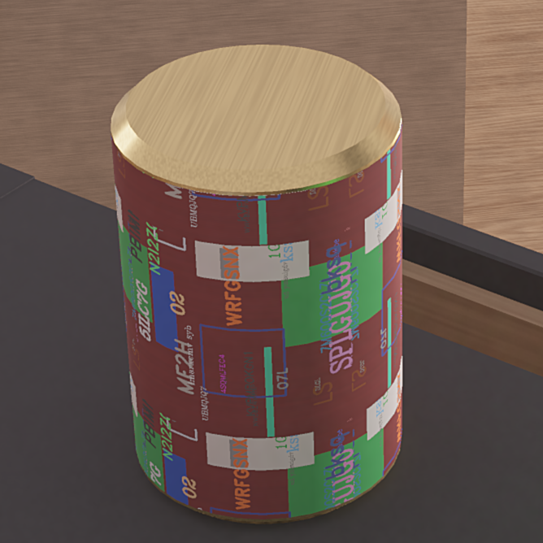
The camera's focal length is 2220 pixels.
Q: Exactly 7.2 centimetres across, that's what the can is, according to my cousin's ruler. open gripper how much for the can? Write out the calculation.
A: Real size = 7.2 cm (your figure)
Answer: 7.2 cm
